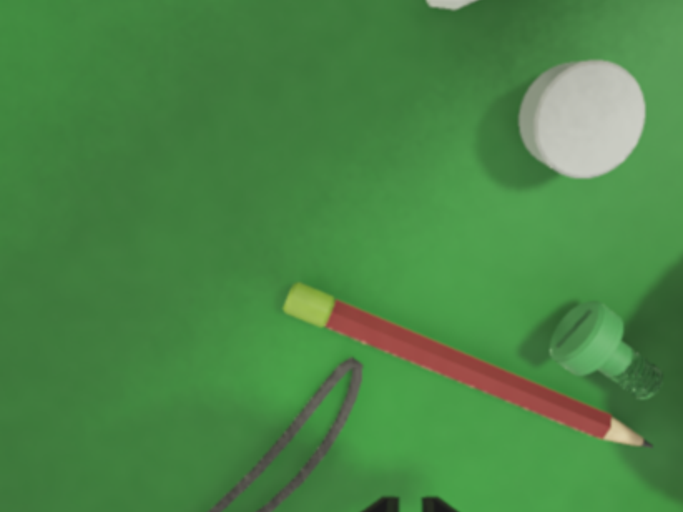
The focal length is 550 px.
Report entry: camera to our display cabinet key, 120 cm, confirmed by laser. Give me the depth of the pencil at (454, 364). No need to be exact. 17 cm
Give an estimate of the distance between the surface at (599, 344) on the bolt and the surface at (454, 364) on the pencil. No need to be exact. 4 cm
